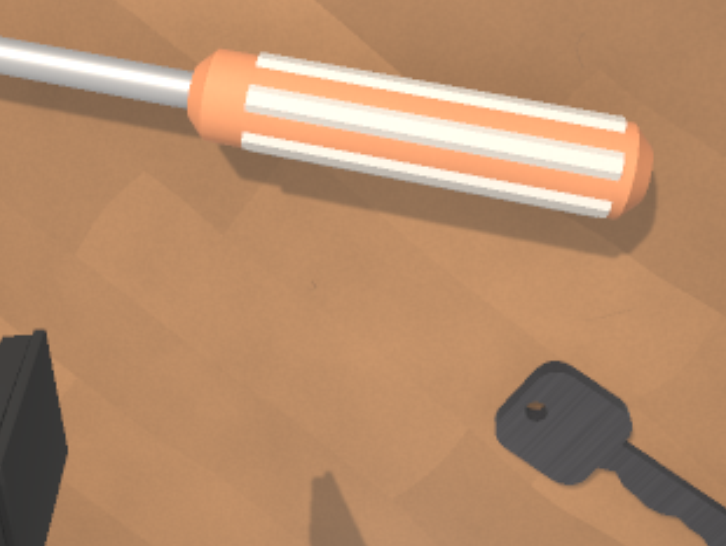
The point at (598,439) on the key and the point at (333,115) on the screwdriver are 78 millimeters apart.
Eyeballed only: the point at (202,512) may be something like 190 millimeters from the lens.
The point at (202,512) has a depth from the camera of 206 millimeters.
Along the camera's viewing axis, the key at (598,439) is 183 millimeters out.
